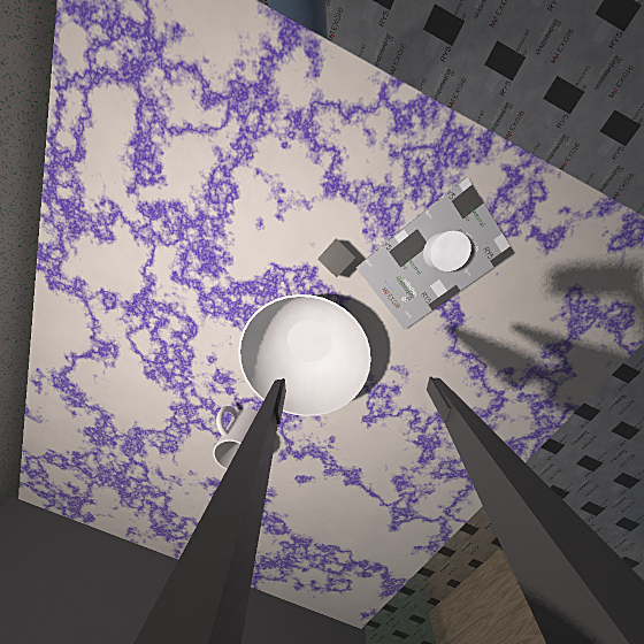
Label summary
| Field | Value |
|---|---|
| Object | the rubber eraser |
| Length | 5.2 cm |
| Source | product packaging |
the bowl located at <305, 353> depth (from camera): 42.7 cm
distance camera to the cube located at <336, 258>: 34.1 cm
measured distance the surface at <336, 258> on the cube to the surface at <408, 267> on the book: 11.4 cm
